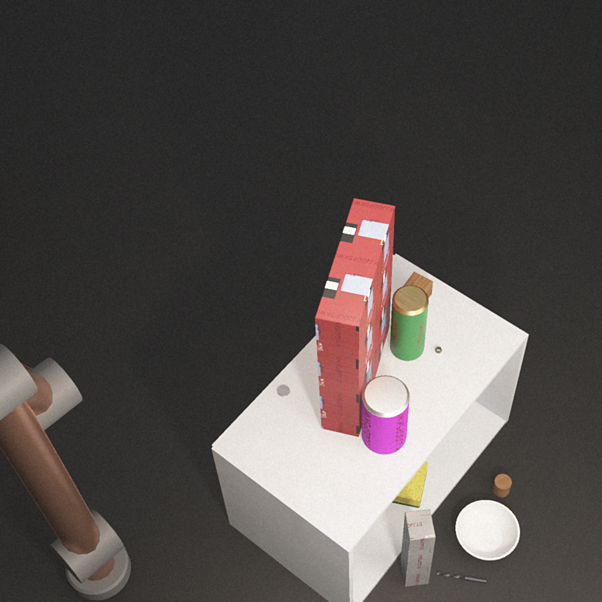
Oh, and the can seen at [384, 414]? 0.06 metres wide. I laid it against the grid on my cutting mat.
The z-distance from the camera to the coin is 1.56 metres.
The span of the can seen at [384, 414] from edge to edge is 0.06 metres.
